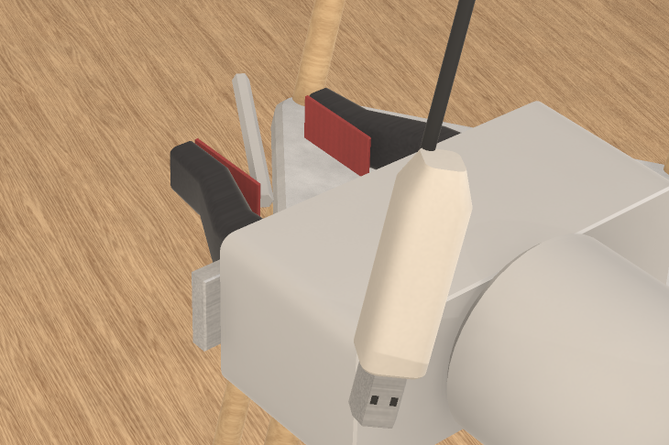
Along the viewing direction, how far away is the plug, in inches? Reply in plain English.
Approximately 12.8 inches.
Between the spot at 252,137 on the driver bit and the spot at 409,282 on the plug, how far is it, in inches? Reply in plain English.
Roughly 10.4 inches.
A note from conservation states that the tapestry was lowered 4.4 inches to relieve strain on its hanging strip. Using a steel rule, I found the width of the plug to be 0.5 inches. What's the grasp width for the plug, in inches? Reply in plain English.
0.5 inches wide.
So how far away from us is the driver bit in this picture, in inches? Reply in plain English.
The camera is 21 inches from the driver bit.
